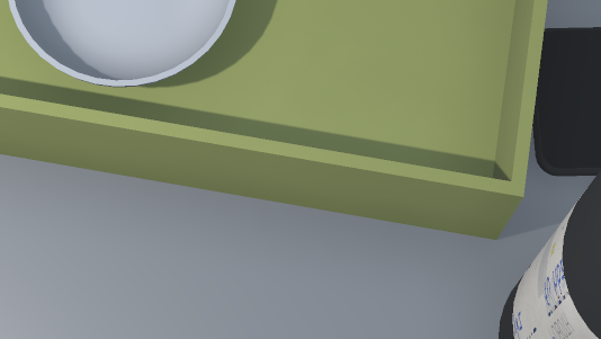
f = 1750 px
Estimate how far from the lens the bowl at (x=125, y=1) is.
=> 34.2 inches
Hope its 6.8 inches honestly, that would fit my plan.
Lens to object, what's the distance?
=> 34.2 inches
